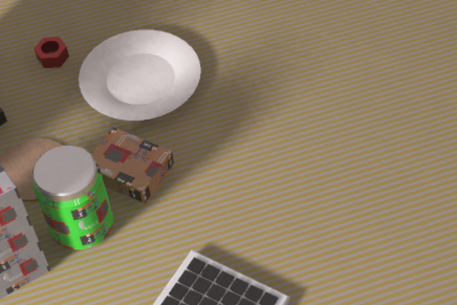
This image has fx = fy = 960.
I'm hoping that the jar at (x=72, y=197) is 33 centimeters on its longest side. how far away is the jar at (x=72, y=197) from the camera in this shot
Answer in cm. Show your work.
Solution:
True size ≈ 12.5 cm
Edges: (57, 146), (86, 247)
Size in pixels = √((86 − 57)² + (247 − 146)²) = 105 px
Depth = focal length × true size ÷ size in pixels = 960 × 12.5 ÷ 105 = 114.3 cm
